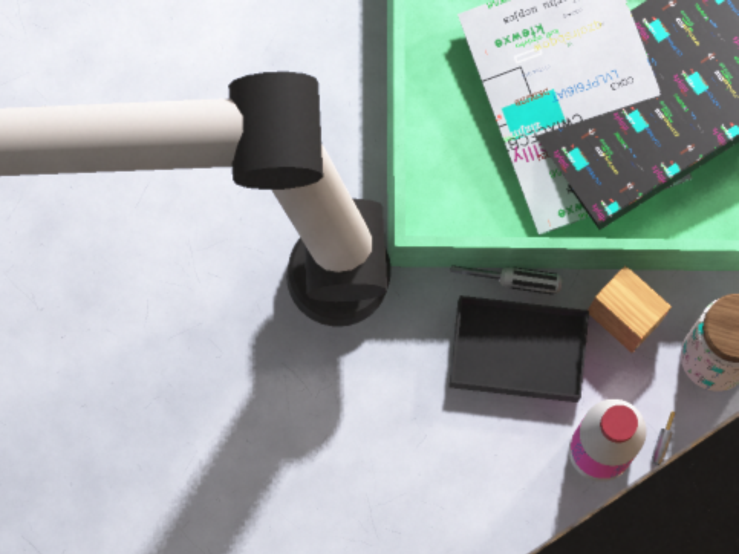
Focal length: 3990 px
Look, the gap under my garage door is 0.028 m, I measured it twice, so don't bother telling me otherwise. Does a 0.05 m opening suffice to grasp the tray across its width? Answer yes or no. no
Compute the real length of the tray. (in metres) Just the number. 0.11
